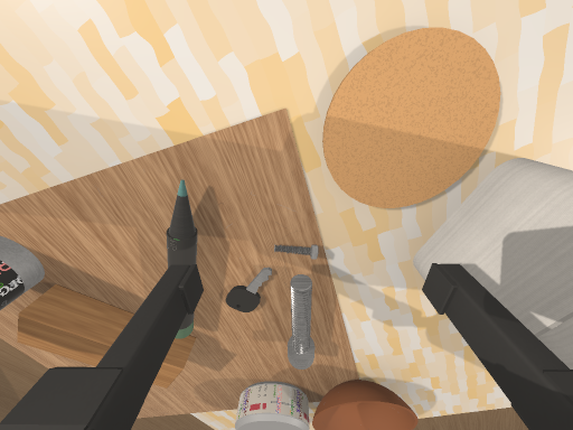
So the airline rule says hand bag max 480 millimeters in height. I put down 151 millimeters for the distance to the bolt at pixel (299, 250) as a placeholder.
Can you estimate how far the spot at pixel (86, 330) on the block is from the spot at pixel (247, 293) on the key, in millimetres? 131 mm
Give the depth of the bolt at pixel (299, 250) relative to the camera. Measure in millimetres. 146 mm
